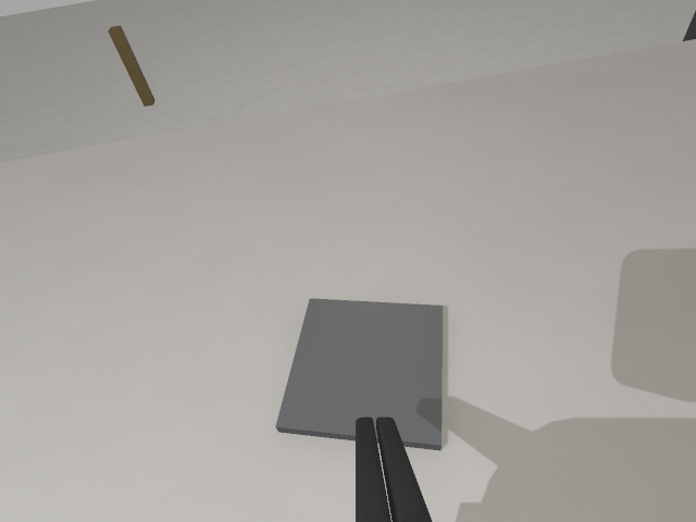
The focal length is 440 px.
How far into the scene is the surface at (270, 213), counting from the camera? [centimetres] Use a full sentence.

Seen from the camera, the surface at (270, 213) lies at a depth of 27.8 cm.

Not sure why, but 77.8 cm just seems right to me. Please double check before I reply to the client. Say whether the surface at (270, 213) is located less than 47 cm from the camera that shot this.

yes

